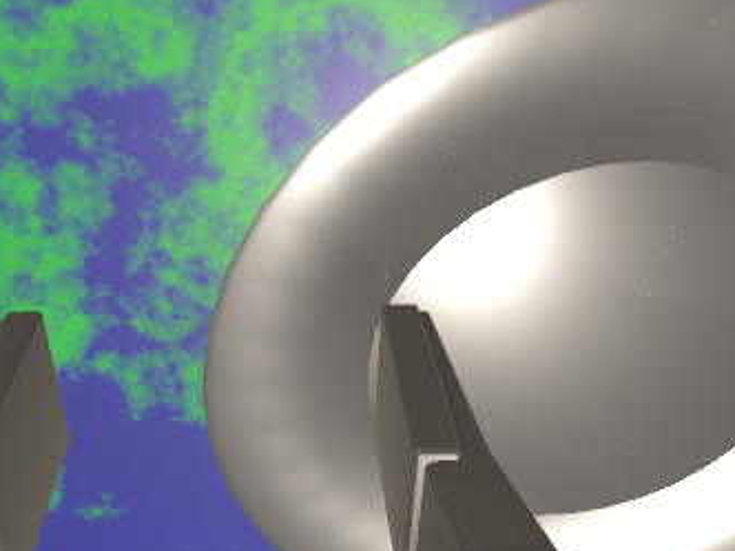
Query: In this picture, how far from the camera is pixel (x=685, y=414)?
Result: ~11.1 in
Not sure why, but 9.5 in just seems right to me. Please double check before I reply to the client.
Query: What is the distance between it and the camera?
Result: ~11.1 in
